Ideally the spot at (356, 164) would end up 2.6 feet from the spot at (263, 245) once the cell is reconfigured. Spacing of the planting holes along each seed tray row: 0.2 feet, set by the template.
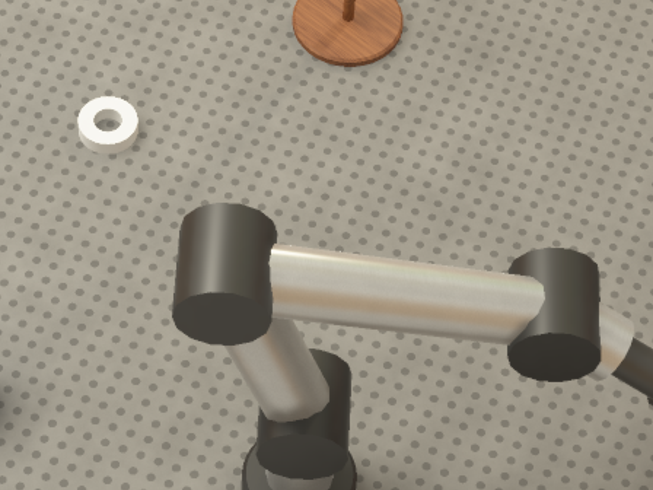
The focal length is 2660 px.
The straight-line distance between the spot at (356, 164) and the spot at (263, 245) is 1.9 feet.
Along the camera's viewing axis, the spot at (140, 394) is 9.1 feet out.
